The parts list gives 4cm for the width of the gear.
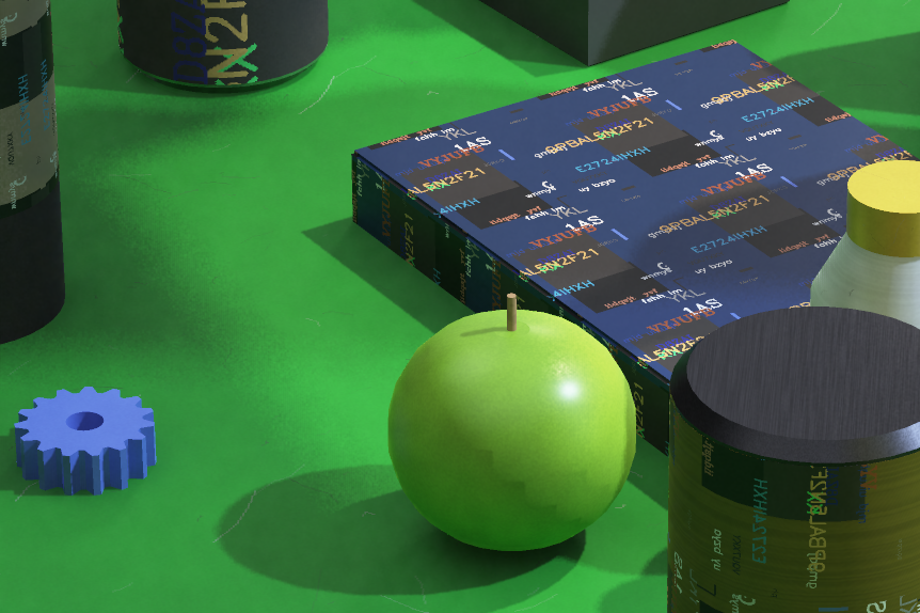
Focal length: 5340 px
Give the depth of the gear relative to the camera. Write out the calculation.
Real size = 4.0 cm (given)
Opposite edges: (16, 441), (155, 441)
Size in the image = 155 − 16 = 139 px
Distance = focal length × real size / size in the image = 5340 × 4.0 / 139 = 153.7 cm
